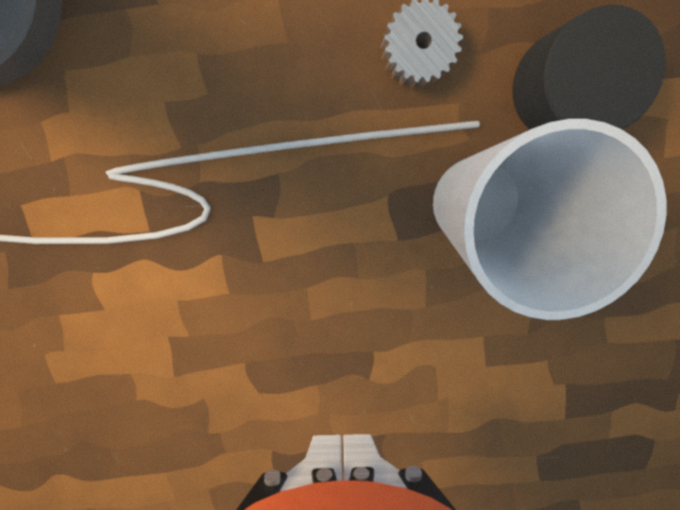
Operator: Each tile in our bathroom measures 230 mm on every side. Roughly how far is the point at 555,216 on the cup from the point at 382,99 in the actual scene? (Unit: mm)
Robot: 101
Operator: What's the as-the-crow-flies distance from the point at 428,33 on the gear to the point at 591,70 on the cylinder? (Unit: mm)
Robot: 72
